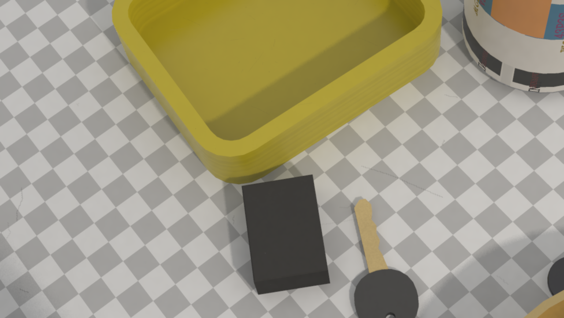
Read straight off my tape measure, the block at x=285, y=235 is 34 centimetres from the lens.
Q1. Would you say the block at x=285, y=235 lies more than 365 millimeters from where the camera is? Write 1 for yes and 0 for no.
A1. 0

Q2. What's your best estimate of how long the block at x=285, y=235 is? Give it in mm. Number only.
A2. 35

